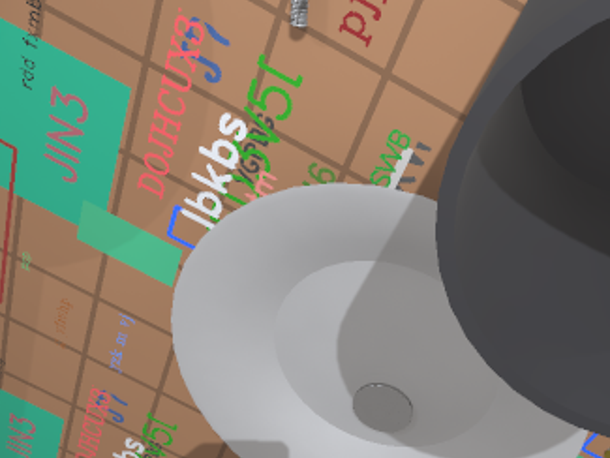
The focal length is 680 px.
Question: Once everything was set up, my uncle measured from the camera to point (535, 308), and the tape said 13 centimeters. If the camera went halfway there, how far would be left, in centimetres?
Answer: 6.5

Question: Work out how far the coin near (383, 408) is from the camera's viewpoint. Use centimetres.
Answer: 26.1

